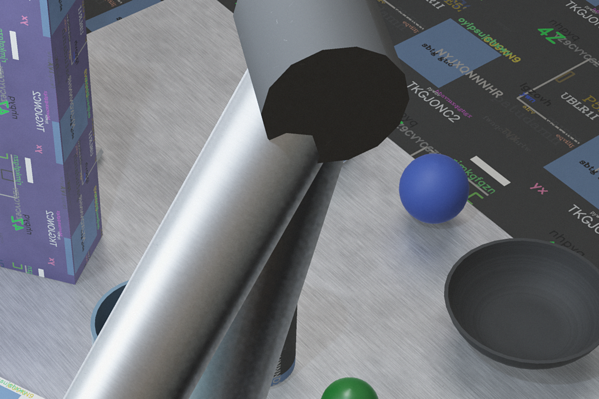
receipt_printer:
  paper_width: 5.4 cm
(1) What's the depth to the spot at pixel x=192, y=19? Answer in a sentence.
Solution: Relative to the camera, the spot at pixel x=192, y=19 sits at a depth of 153.1 cm.
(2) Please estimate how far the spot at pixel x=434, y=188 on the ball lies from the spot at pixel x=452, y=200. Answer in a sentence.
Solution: The distance from the spot at pixel x=434, y=188 on the ball to the spot at pixel x=452, y=200 is 1.8 cm.
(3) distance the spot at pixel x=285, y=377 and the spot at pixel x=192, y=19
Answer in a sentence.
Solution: The straight-line distance between the spot at pixel x=285, y=377 and the spot at pixel x=192, y=19 is 44.7 cm.
